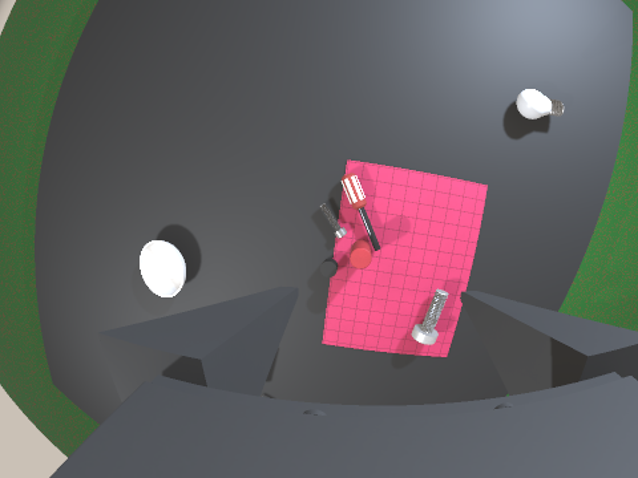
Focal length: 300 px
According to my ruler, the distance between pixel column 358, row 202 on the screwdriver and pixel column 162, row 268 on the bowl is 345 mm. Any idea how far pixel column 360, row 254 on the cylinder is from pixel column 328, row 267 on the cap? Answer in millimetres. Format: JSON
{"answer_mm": 64}
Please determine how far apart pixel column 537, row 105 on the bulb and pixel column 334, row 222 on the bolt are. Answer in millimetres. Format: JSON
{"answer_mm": 332}
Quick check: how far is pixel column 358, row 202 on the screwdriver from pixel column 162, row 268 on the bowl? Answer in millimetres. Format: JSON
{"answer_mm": 345}
